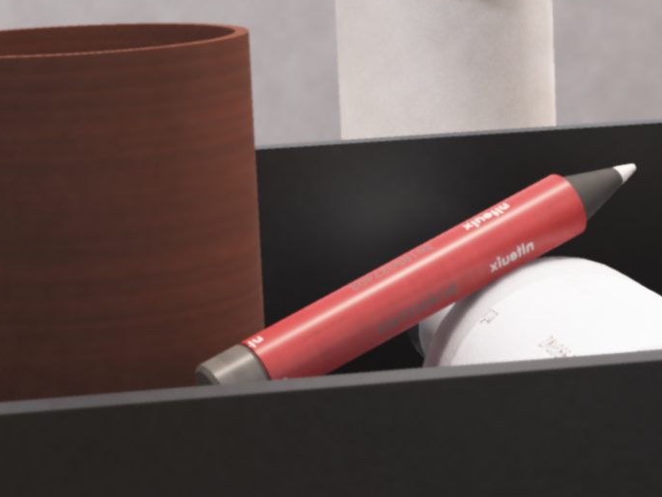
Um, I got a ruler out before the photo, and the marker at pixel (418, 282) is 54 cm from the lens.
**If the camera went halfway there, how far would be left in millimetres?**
Going by the figure you gave, it's 270mm.

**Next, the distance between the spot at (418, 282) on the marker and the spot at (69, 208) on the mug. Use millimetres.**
Taking depth into account, the spot at (418, 282) on the marker and the spot at (69, 208) on the mug are 75mm apart.

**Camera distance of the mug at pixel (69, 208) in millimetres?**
The camera sees the mug at pixel (69, 208) at a depth of 533mm.

